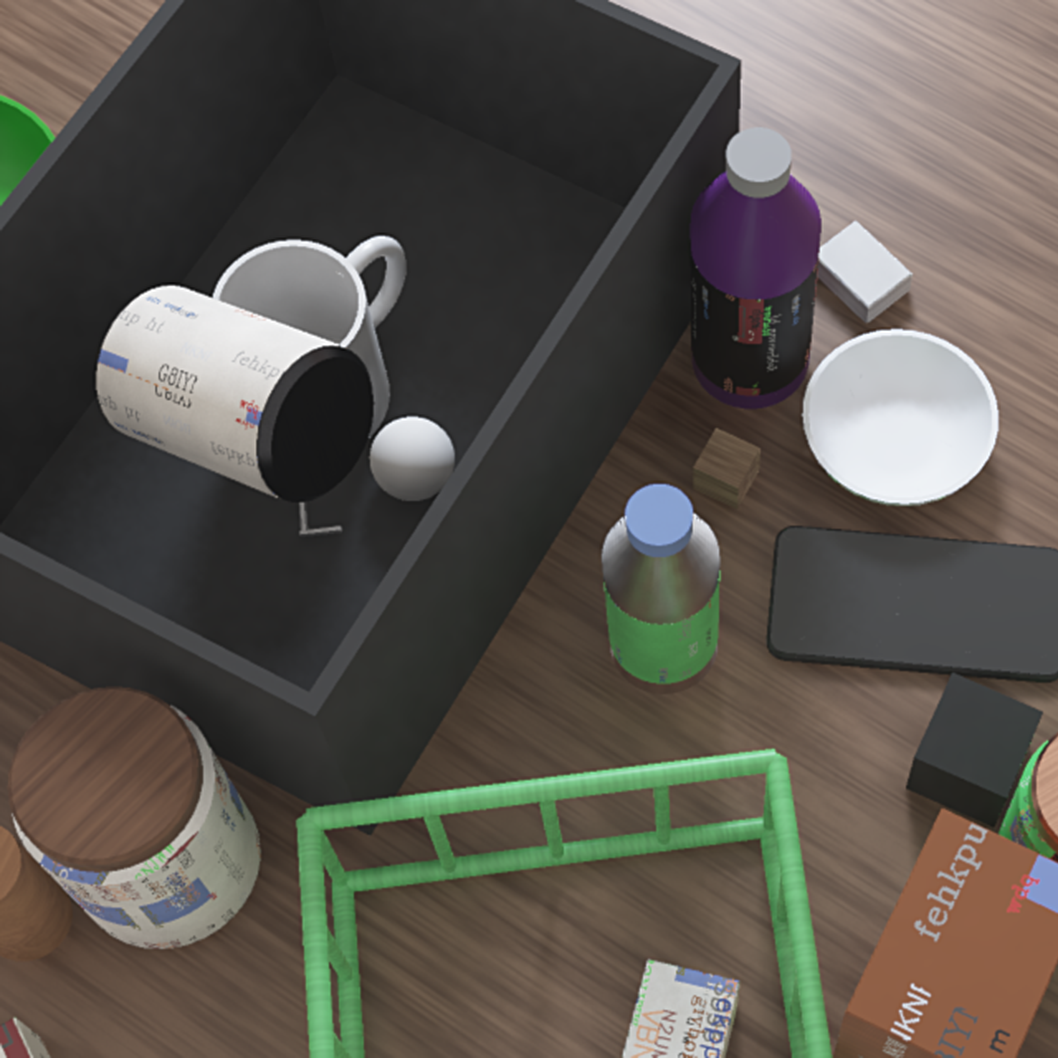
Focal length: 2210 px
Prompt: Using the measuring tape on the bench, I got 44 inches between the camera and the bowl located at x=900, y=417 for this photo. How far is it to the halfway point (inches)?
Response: 22 inches

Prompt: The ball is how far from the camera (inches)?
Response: about 41.6 inches

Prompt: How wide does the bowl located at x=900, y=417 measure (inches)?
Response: about 3.8 inches

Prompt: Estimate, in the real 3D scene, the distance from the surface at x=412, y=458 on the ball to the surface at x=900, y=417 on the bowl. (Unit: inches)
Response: about 9.7 inches

